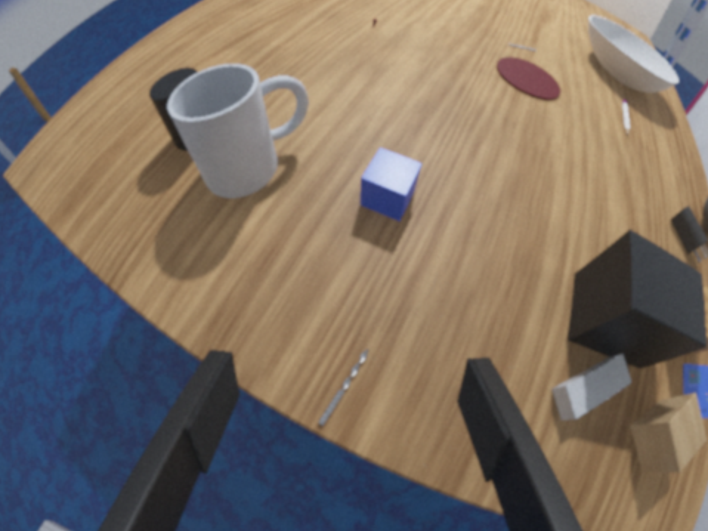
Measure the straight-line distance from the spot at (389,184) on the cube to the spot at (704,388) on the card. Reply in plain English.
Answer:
Measured point to point, the spot at (389,184) on the cube and the spot at (704,388) on the card are 37.3 centimetres apart.
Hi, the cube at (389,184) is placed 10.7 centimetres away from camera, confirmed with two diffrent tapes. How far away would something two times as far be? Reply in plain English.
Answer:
That comes to 21.4 centimetres.
